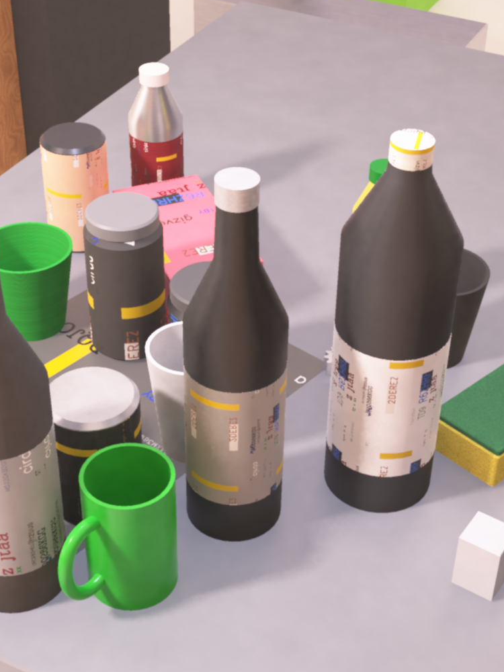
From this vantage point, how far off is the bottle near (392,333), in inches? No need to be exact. Its depth is about 34 in.
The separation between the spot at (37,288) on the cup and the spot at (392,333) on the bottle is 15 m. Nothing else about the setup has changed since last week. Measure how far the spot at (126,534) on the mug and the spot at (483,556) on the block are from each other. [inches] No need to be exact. Around 10 in.
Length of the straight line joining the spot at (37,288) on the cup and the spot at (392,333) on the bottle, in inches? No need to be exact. Roughly 15 in. The 15 m figure must have the wrong number or unit.
